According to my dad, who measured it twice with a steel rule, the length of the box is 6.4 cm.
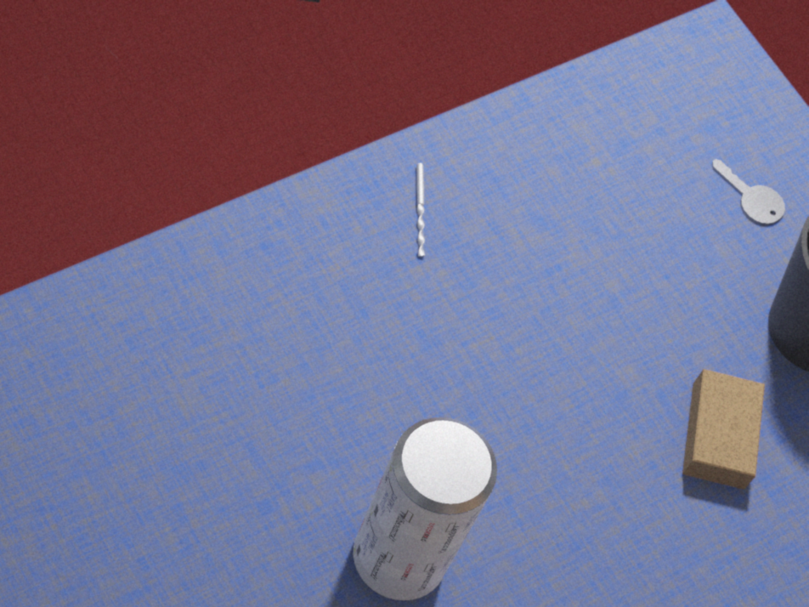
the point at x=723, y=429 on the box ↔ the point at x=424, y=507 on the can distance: 25 cm
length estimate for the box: 6.4 cm
